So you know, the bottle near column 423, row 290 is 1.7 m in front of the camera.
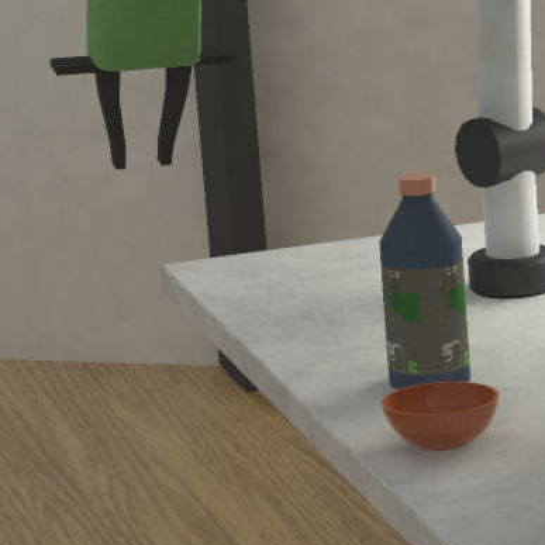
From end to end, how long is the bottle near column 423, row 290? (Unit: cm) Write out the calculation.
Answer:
Distance = 170.0 cm (as stated)
Opposite edges: (415, 173), (430, 382)
Apparent span = sqrt((430 - 415)^2 + (382 - 173)^2) = 210 px
Focal length: about 2820 px
Real span = distance * apparent span / focal length = 170.0 * 210 / 2820 = 12.7 cm
